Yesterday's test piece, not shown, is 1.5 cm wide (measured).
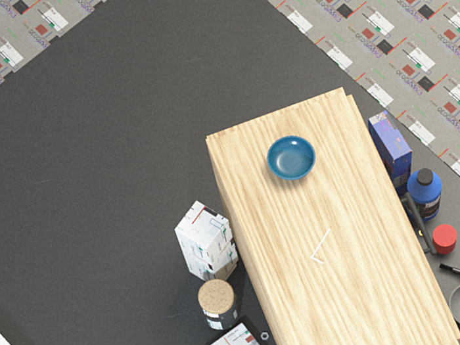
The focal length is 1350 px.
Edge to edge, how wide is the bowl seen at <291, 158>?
I'd estimate 8 cm.
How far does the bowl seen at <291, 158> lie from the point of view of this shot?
223 cm, roughly.
